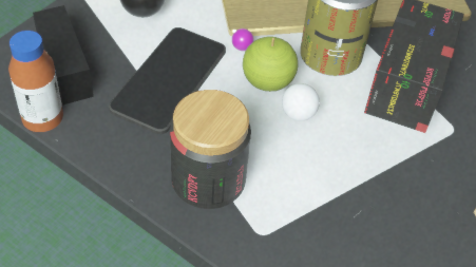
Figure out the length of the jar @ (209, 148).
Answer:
0.115 m.
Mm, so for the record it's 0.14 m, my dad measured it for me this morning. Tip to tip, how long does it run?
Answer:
0.14 m.
